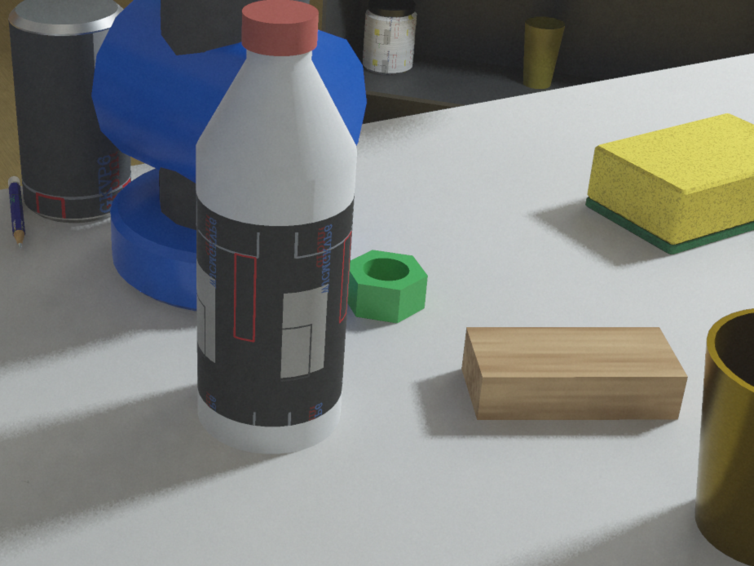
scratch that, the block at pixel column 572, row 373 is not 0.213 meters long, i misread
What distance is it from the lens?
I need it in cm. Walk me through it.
Real size: about 10.0 cm
Endpoints: (463, 373), (685, 373)
Size in pixels = 685 - 463 = 222 px
Focal length: about 1270 px
Distance = focal length * real size / size in pixels = 1270 * 10.0 / 222 = 57.2 cm
